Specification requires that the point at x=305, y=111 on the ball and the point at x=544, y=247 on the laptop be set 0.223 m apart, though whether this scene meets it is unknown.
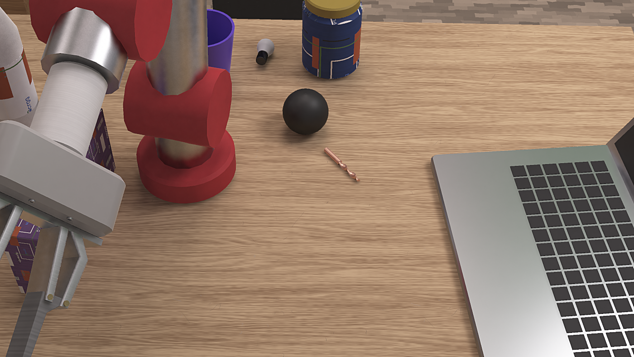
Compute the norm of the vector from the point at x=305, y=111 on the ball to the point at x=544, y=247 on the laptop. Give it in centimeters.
30.8 cm.
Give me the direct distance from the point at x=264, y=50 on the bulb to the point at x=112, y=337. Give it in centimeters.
44.3 cm.
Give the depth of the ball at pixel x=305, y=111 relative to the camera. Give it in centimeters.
100.8 cm.
